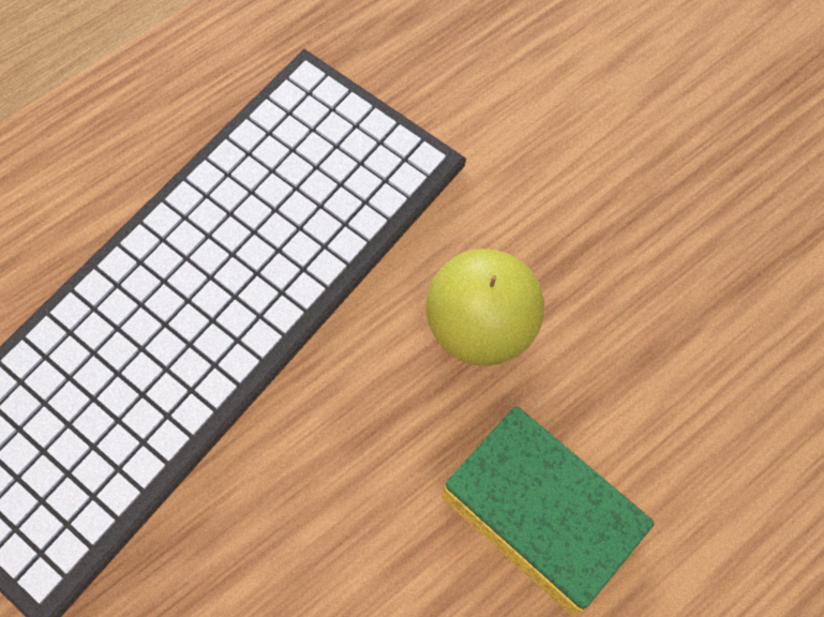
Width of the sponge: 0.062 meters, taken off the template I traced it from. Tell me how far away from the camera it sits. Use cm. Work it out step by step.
Actual span = 6.2 cm, as given
Opposite edges: (507, 555), (586, 463)
Span in the image = √((586 - 507)² + (555 - 463)²) = 121 px
Focal length ≈ 1050 px
Distance from the camera = focal length · actual span / span in the image = 1050 · 6.2 / 121 = 53.8 cm
